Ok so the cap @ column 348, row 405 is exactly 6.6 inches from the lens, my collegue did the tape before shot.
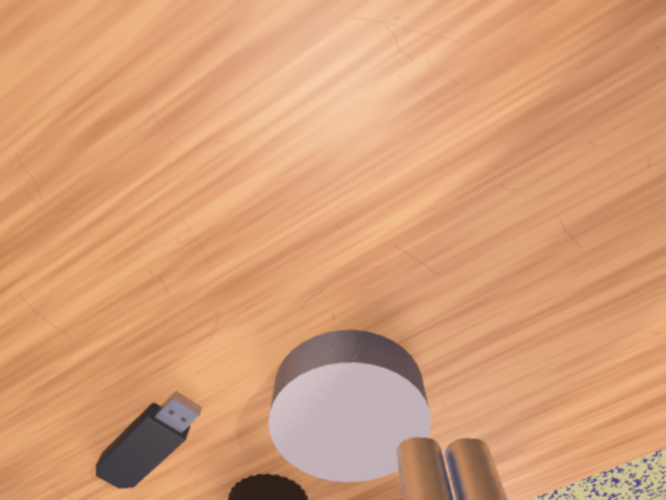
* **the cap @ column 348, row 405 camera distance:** 6.6 inches.
